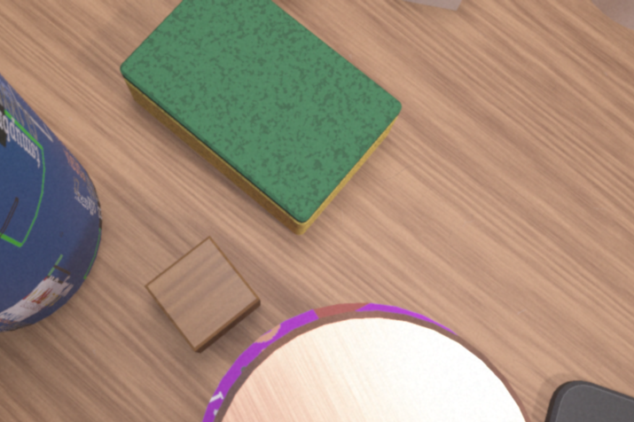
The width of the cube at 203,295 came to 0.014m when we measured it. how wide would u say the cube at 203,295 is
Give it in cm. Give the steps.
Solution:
Physical size = 1.4 cm (given)
There's nothing to calculate: the width is 1.4 cm.
